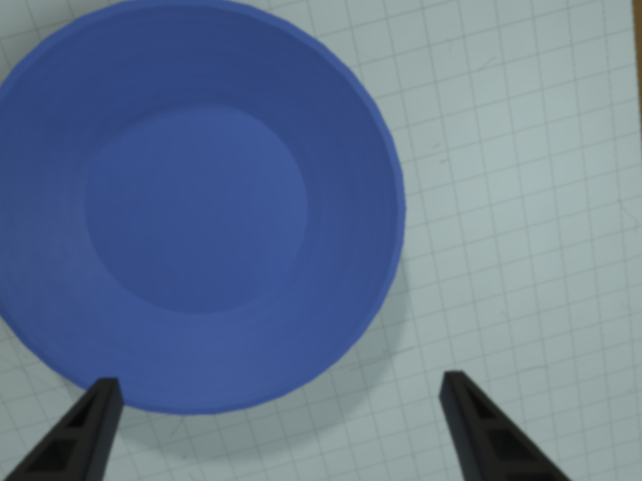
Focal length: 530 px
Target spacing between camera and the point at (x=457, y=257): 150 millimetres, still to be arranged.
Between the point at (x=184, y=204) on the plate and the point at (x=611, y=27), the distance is 176 millimetres.
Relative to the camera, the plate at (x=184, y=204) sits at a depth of 200 millimetres.
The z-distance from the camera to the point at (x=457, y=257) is 227 millimetres.
